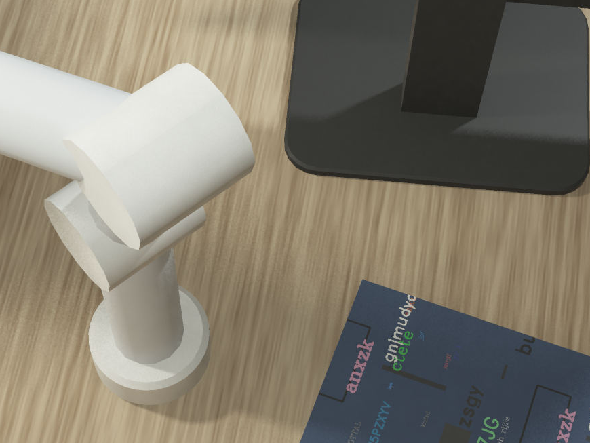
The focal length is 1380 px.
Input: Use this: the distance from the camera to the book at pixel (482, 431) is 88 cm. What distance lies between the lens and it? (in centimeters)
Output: 88 centimetres.
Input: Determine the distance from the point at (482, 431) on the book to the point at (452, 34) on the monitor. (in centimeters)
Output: 26 centimetres.
